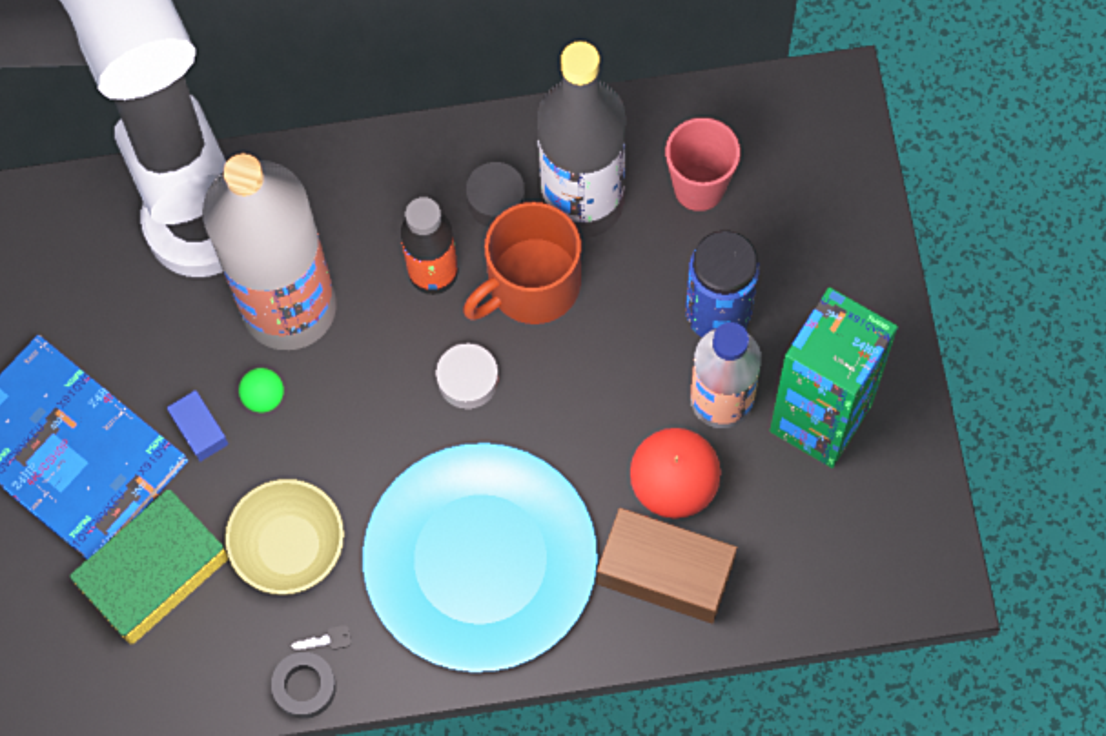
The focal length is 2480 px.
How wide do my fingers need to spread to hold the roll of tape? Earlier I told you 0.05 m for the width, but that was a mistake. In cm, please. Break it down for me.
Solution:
Distance from the camera ≈ 213.7 cm
Endpoints: (272, 684), (336, 684)
Size in pixels = 336 - 272 = 64 px
True size = distance from the camera * size in pixels / focal length = 213.7 * 64 / 2480 = 5.5 cm
